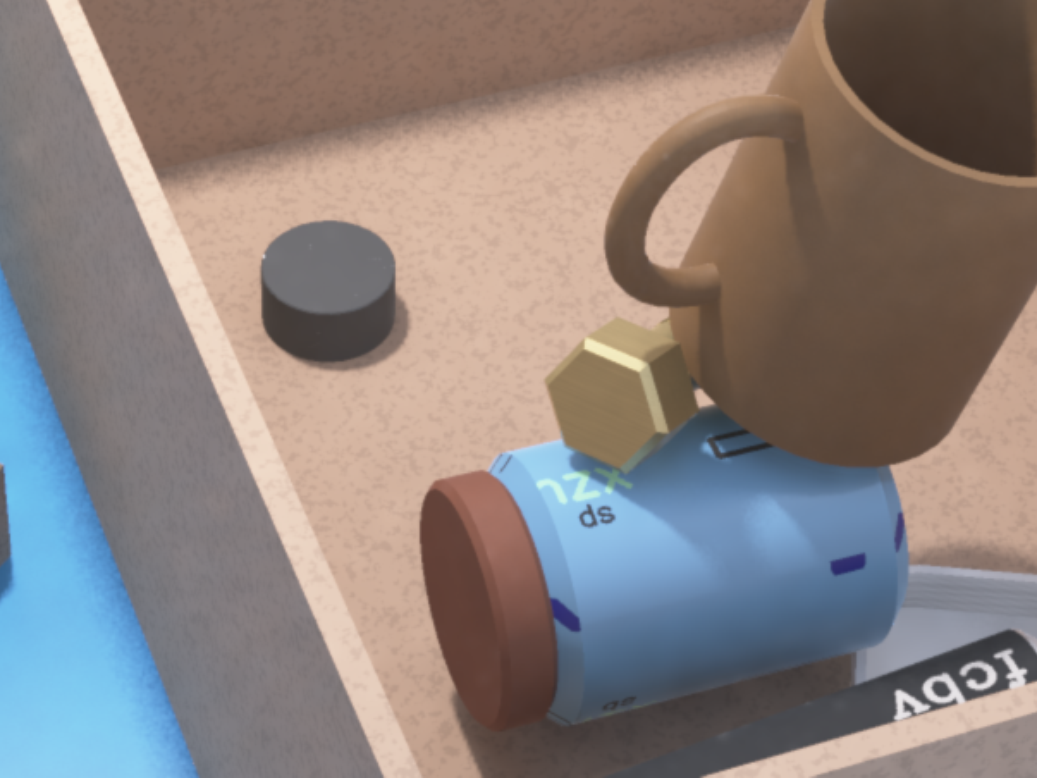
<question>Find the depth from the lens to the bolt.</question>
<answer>Close to 92.4 cm.</answer>
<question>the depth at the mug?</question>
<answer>Looks like 88.1 cm.</answer>
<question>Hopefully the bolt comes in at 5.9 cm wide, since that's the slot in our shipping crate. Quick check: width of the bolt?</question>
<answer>It's about 3.8 cm across.</answer>
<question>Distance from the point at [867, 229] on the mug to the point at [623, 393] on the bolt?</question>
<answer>~8.2 cm</answer>
